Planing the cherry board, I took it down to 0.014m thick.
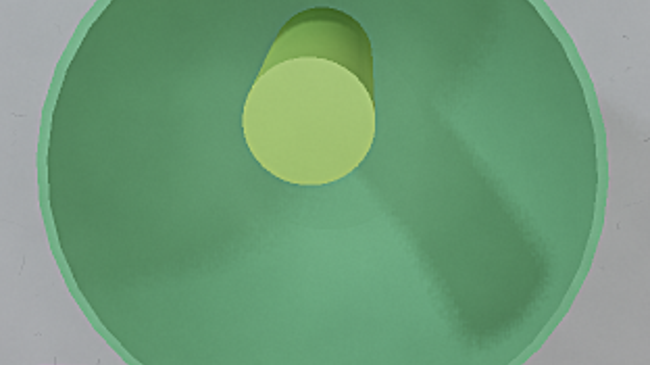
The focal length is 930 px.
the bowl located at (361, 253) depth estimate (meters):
0.32
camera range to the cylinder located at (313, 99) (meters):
0.222
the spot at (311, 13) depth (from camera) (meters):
0.281
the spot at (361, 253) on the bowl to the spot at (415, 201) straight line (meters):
0.026
